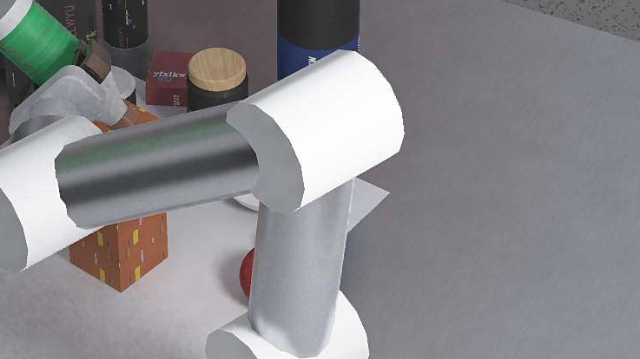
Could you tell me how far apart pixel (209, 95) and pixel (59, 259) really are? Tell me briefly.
Pixel (209, 95) and pixel (59, 259) are 0.24 m apart.

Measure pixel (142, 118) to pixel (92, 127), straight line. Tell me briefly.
Straight-line distance, pixel (142, 118) to pixel (92, 127): 0.35 m.

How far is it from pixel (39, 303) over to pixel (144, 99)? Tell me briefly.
The direct distance between pixel (39, 303) and pixel (144, 99) works out to 0.35 m.

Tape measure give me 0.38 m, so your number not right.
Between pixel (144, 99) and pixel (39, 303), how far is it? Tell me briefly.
Going straight from pixel (39, 303) to pixel (144, 99) covers 0.38 m.

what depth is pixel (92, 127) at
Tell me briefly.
The z-distance from the camera to pixel (92, 127) is 2.33 m.

